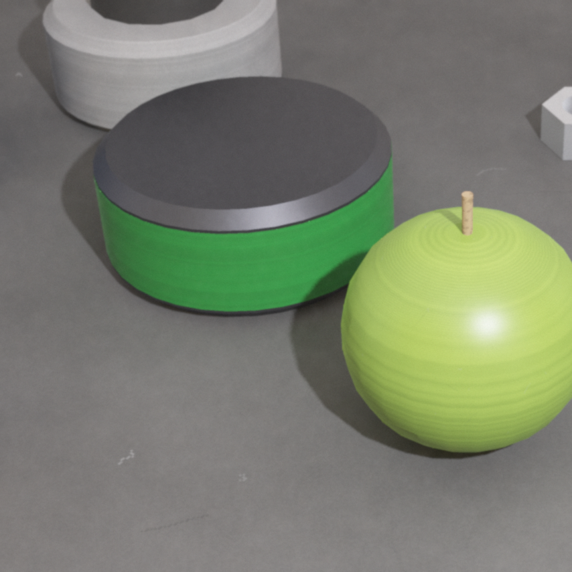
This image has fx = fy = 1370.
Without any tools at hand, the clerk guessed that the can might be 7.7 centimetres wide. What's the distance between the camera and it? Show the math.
Actual size ~ 8.1 cm
Opposite edges: (98, 203), (392, 189)
Size in pixels = sqrt((392 - 98)**2 + (203 - 189)**2) = 294 px
Distance = focal length * actual size / size in pixels = 1370 * 8.1 / 294 = 37.7 cm
